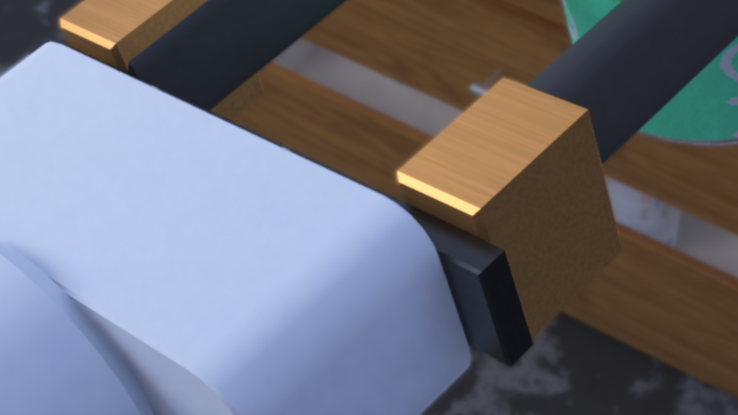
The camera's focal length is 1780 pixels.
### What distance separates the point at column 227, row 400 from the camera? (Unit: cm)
About 24.1 centimeters.

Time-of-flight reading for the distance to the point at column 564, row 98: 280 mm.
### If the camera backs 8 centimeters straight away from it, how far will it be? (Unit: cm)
36 centimeters.

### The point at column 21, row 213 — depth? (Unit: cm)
About 27.9 centimeters.

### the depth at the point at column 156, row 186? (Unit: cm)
About 27.5 centimeters.

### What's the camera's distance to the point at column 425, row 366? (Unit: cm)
About 26.5 centimeters.

